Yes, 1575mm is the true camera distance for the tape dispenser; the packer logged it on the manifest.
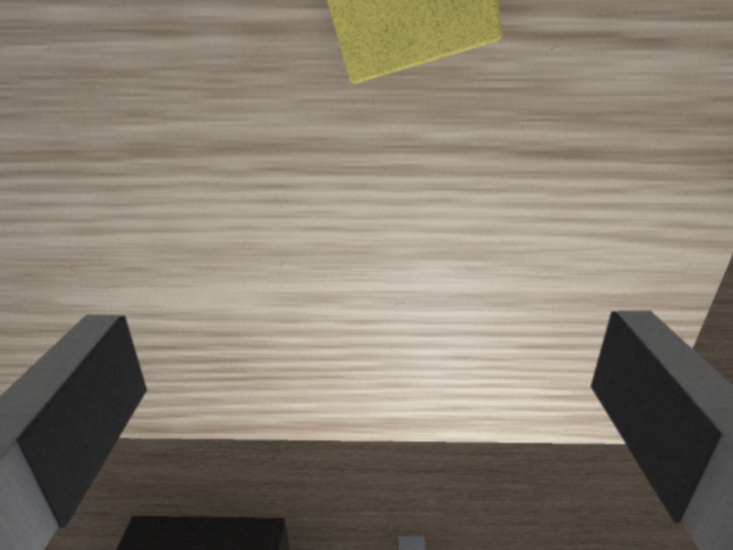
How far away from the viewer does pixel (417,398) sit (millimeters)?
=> 451
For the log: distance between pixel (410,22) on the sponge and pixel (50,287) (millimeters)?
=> 353
